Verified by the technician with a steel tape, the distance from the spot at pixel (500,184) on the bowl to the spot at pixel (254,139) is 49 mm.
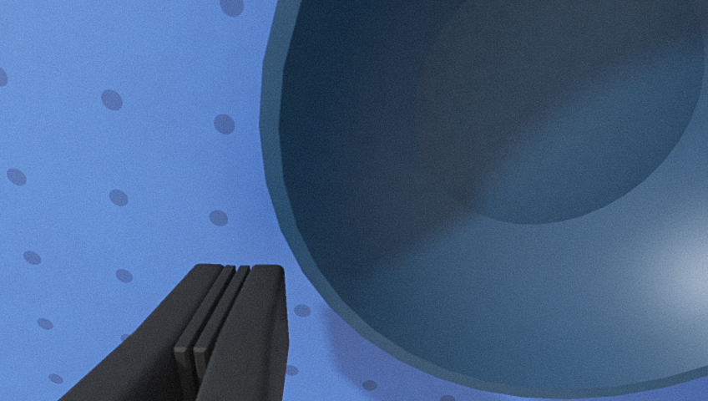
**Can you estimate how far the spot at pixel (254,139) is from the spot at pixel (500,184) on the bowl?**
49 mm

